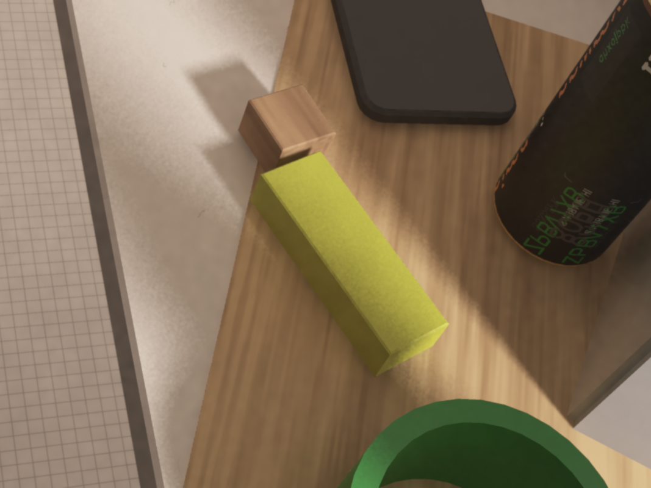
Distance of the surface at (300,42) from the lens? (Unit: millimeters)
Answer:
approximately 511 mm
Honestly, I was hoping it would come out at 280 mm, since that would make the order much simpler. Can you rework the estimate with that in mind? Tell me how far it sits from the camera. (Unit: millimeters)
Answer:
approximately 511 mm
